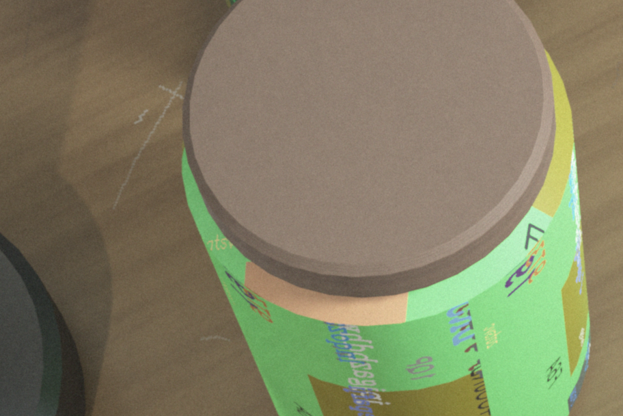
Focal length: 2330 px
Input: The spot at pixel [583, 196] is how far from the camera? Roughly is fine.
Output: 25 inches
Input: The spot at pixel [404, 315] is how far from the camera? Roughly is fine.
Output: 20 inches
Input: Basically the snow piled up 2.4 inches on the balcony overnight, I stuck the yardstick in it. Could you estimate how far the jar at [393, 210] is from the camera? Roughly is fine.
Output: 19 inches
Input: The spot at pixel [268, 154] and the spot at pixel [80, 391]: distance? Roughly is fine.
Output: 6 inches
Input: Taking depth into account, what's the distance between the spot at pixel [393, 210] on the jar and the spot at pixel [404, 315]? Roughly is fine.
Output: 1 inch
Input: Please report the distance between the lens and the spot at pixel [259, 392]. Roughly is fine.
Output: 25 inches
